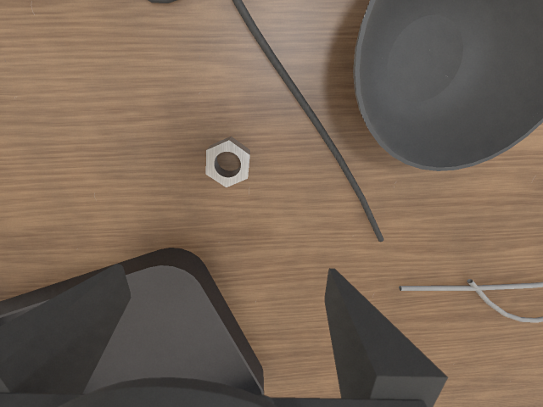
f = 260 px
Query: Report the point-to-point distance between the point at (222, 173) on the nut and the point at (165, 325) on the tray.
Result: around 23 cm
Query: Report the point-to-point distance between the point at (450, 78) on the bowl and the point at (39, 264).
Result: around 46 cm
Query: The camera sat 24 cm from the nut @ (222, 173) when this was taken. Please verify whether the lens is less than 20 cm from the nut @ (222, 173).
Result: no
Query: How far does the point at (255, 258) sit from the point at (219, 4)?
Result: around 24 cm
